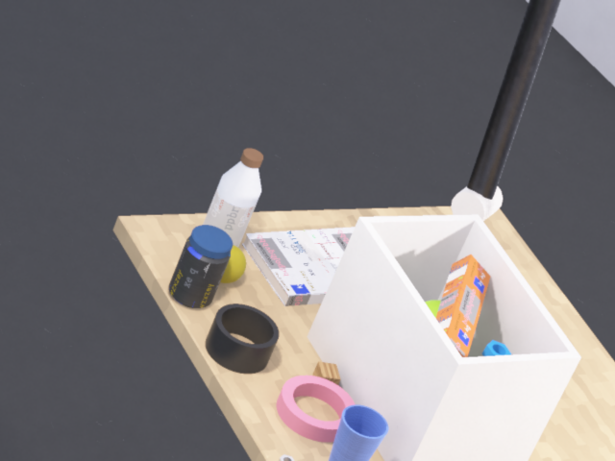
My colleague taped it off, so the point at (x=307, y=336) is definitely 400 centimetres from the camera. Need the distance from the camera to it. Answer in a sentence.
The camera is separated from the point at (x=307, y=336) by 400 centimetres.
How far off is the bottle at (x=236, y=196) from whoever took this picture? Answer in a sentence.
Measured from the camera, the bottle at (x=236, y=196) is 399 centimetres away.
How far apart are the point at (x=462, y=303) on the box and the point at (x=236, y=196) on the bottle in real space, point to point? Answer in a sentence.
From the point at (x=462, y=303) on the box to the point at (x=236, y=196) on the bottle it is 40 centimetres.
